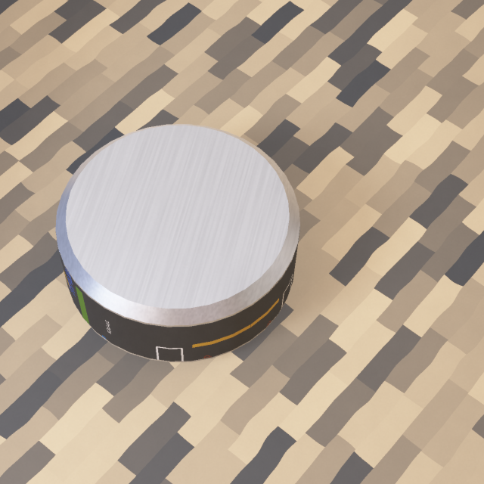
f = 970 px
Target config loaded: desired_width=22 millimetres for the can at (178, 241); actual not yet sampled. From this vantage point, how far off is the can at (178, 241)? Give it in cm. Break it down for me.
Actual size ≈ 8.2 cm
Edge pixels: (57, 243), (297, 243)
Size in the image = 297 − 57 = 240 px
Distance = focal length × actual size / size in the image = 970 × 8.2 / 240 = 33.1 cm
